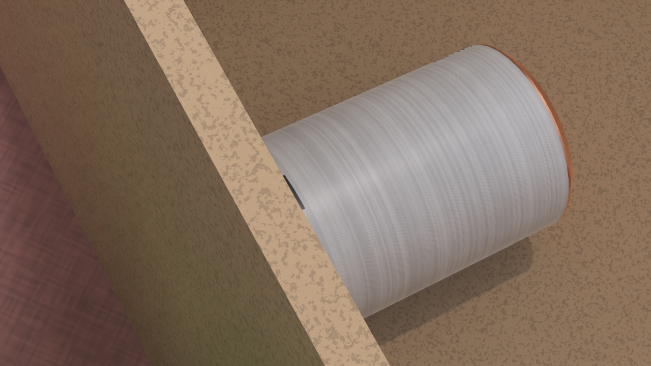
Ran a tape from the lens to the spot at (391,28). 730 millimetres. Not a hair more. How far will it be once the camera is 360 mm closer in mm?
370 mm
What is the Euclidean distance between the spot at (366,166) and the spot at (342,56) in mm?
150 mm
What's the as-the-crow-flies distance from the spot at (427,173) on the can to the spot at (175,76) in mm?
237 mm
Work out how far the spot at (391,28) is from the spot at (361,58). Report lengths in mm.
27 mm
